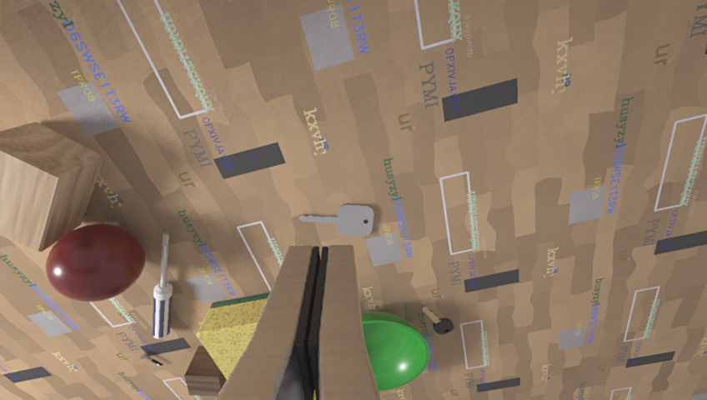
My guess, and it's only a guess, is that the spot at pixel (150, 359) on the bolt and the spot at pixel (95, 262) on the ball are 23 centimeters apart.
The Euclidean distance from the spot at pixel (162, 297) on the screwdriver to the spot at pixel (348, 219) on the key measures 17 centimeters.
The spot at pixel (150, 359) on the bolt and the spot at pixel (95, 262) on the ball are 16 centimeters apart.
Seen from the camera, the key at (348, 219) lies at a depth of 23 centimeters.
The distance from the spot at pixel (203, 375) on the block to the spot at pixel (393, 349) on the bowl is 18 centimeters.
